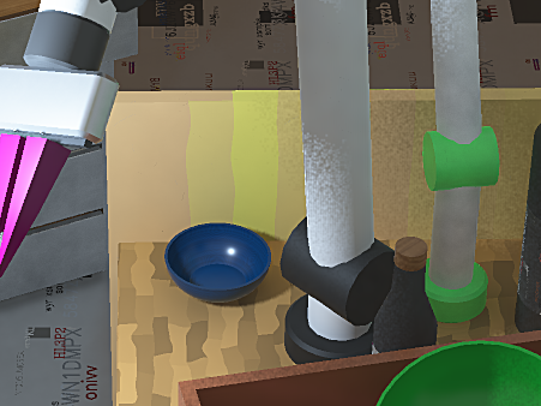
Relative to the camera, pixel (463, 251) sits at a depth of 257 cm.
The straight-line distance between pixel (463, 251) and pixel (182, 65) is 185 cm.
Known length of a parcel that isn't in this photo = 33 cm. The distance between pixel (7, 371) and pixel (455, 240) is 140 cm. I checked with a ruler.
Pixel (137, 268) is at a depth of 283 cm.
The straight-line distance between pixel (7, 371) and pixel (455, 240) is 140 cm.
